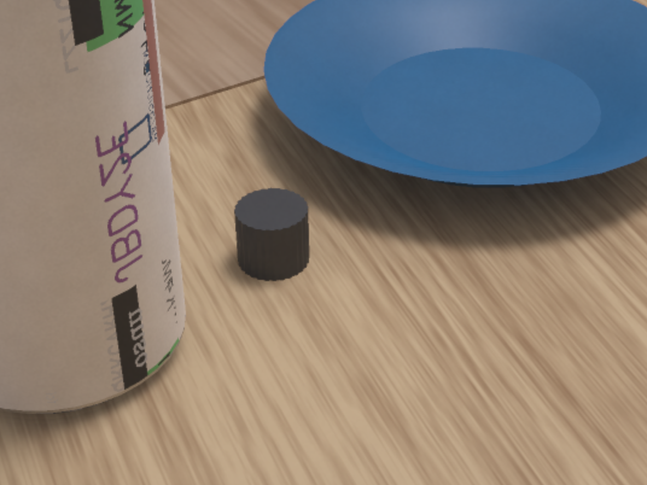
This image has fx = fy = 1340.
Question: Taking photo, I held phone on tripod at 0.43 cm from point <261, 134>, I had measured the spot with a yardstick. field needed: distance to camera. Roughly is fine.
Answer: Roughly 0.43 m. The 0.43 cm figure must have the wrong number or unit.

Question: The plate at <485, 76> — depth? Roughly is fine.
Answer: 0.45 m

